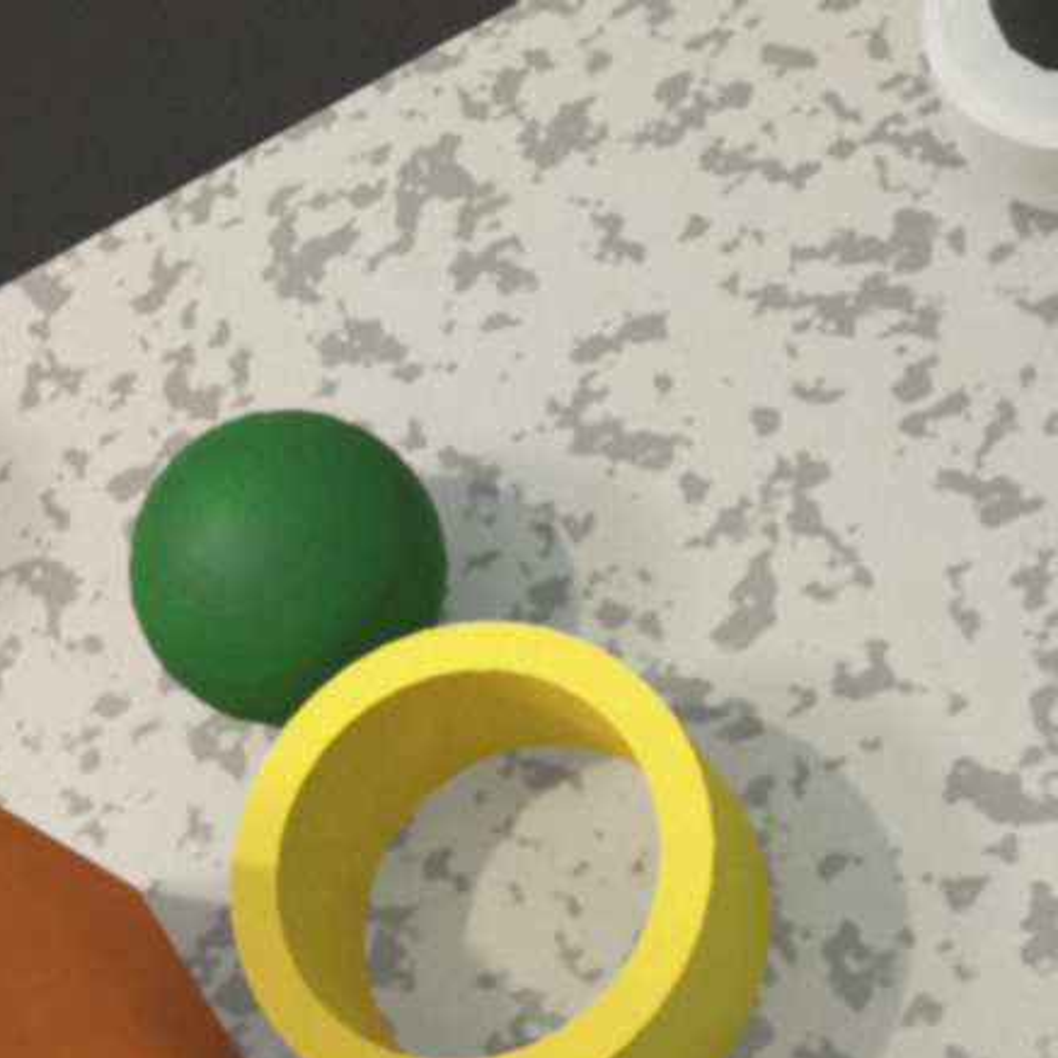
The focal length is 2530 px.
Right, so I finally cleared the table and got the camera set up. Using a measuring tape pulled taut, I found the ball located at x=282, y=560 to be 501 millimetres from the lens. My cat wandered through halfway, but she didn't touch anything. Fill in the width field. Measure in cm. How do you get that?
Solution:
Depth = 50.1 cm (as stated)
Edges: (149, 642), (409, 470)
Size in pixels = sqrt((409 - 149)^2 + (642 - 470)^2) = 312 px
True size = depth * size in pixels / focal length = 50.1 * 312 / 2530 = 6.2 cm
